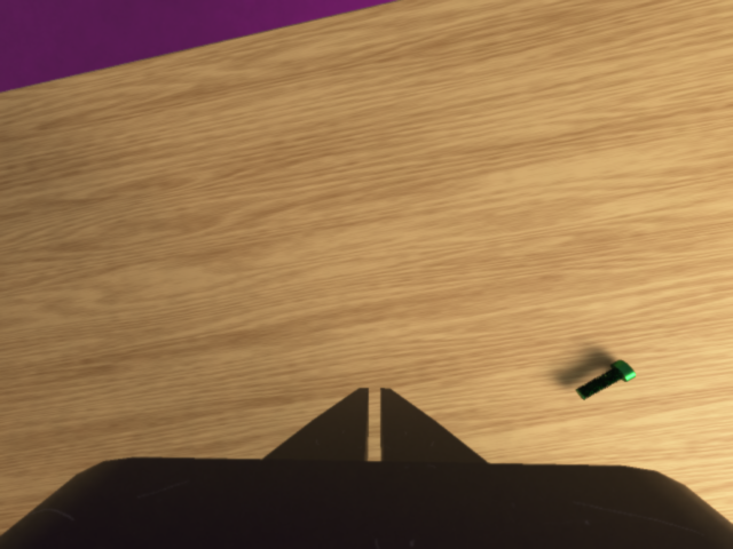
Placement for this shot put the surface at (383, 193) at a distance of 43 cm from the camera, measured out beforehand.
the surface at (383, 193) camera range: 43 cm
